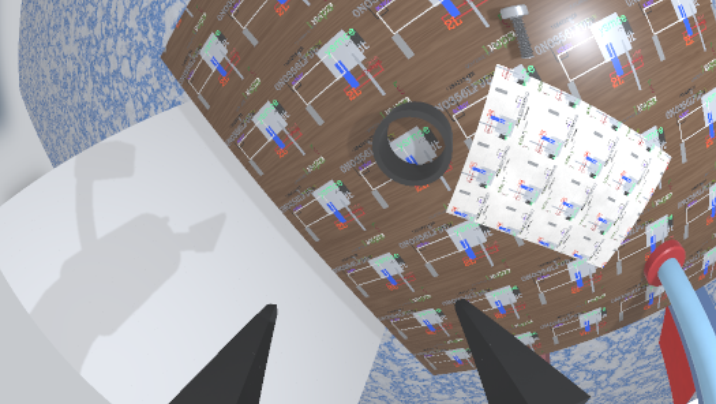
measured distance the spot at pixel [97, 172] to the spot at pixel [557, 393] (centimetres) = 72.1
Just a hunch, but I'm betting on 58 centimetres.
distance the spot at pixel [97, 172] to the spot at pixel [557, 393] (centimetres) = 72.1
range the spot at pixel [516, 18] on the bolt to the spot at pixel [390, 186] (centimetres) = 27.1
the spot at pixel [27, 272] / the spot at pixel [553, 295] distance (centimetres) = 93.2
